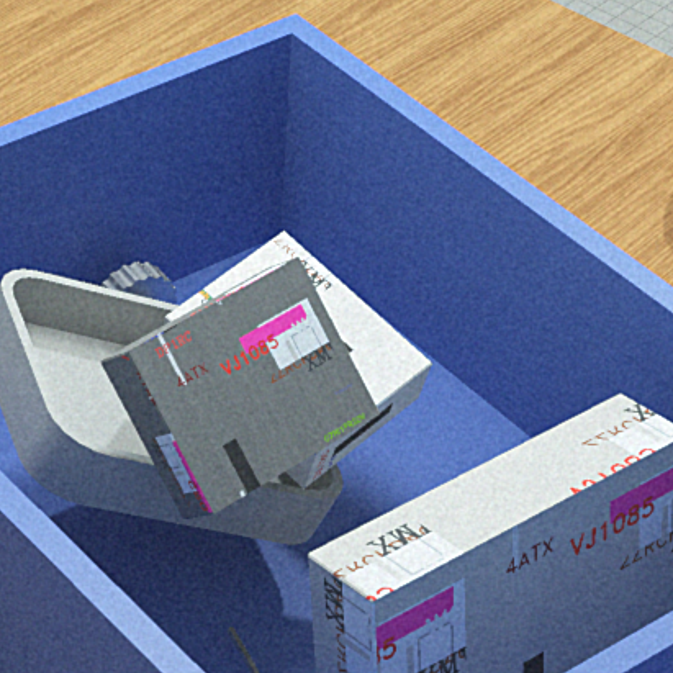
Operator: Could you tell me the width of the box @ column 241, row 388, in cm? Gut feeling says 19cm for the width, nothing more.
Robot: 8.8
